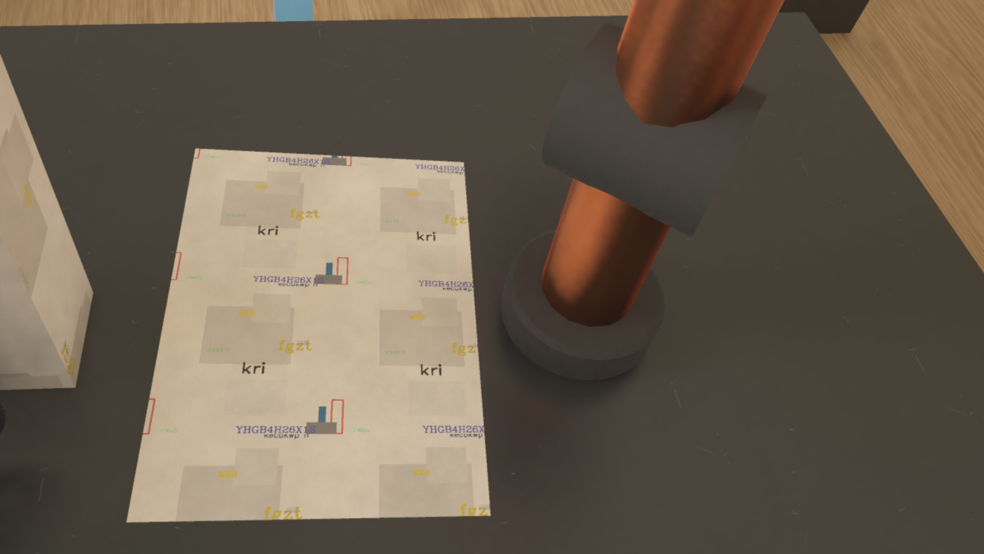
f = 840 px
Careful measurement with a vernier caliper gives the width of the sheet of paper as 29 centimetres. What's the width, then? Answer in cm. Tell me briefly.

Based on your figure, 29 centimeters.

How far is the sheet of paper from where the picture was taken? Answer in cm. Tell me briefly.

It's 78.3 centimeters away.

